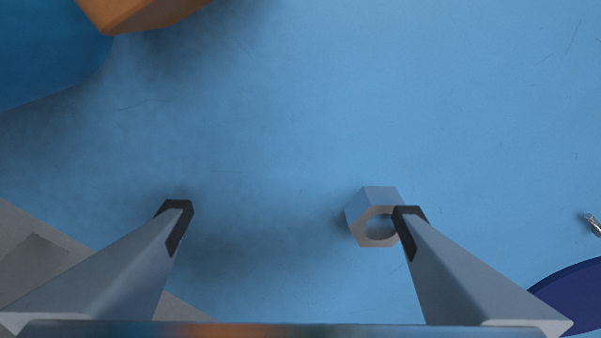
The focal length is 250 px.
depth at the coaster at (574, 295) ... 6.6 in
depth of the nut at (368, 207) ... 4.1 in
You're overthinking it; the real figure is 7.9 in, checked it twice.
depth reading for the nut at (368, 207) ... 7.9 in
